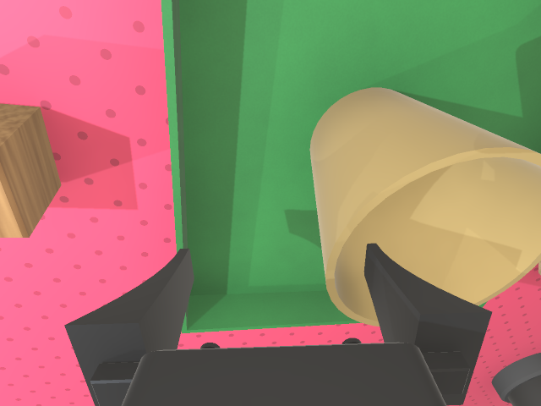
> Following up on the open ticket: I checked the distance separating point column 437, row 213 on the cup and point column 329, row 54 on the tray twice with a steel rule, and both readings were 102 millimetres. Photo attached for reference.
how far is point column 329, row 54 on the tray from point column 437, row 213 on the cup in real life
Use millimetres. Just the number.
102
